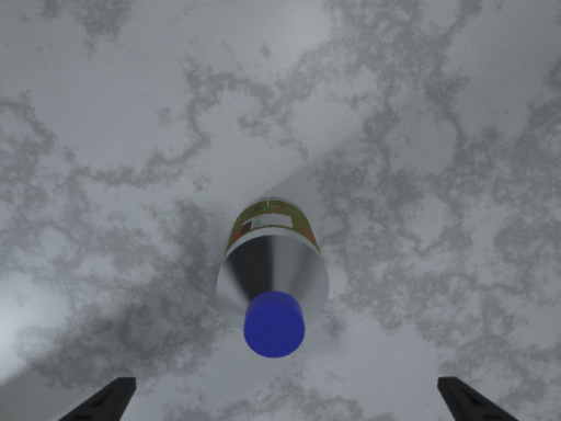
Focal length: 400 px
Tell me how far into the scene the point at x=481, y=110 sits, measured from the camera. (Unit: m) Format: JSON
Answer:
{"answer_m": 0.33}
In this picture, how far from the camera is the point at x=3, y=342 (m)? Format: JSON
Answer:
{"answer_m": 0.37}
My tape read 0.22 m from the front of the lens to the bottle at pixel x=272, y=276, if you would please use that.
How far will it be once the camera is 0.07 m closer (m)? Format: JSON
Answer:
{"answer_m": 0.15}
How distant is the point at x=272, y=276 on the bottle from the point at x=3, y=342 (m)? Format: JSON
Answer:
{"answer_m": 0.31}
